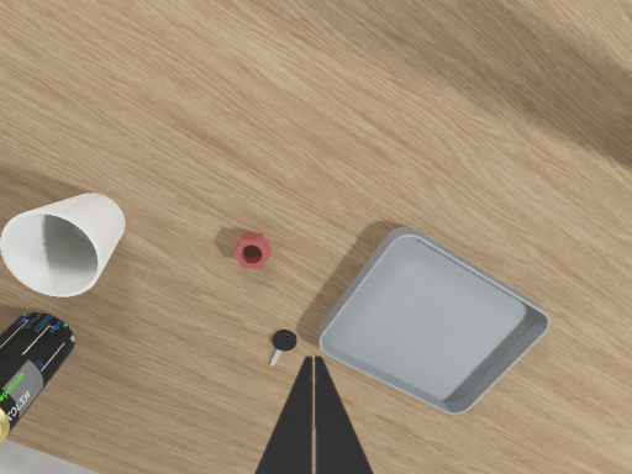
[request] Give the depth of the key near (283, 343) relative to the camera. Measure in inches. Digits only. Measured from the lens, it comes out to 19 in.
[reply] 19
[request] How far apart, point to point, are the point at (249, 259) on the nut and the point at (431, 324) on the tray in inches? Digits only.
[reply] 8.8
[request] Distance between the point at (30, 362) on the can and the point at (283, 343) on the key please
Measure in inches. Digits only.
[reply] 10
